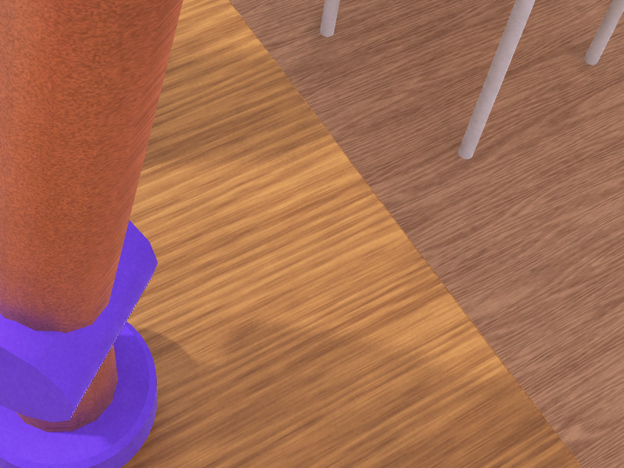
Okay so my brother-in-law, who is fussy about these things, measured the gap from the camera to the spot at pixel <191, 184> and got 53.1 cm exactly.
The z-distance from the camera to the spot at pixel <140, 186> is 52.7 cm.
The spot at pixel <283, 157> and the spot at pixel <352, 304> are 9.4 cm apart.
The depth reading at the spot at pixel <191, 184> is 53.1 cm.
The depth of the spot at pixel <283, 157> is 54.7 cm.
